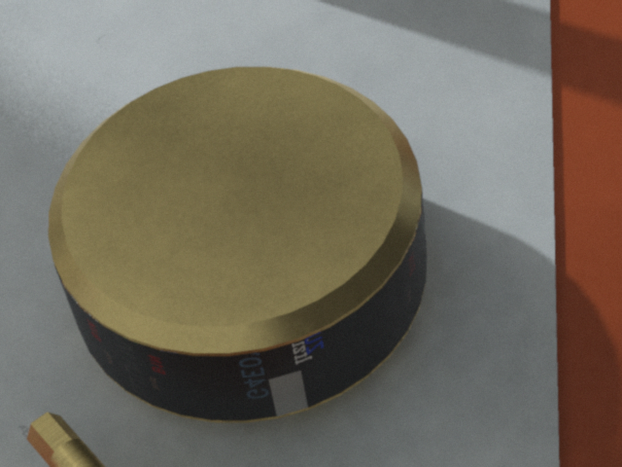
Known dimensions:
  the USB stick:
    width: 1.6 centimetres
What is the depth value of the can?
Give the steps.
Real size ≈ 8.1 cm
Edges: (57, 271), (423, 218)
Apparent size = sqrt((423 - 57)^2 + (271 - 218)^2) = 370 px
Focal length ≈ 1480 px
Depth = focal length * real size / apparent size = 1480 * 8.1 / 370 = 32.4 cm
